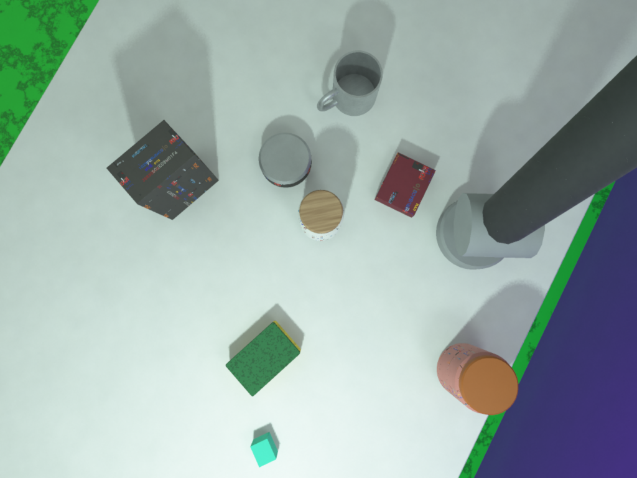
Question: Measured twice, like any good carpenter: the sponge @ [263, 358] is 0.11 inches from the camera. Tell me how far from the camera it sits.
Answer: 0.11 inches can't be right. It looks like about 30 inches.

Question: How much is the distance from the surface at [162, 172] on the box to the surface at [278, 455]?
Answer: 19 inches

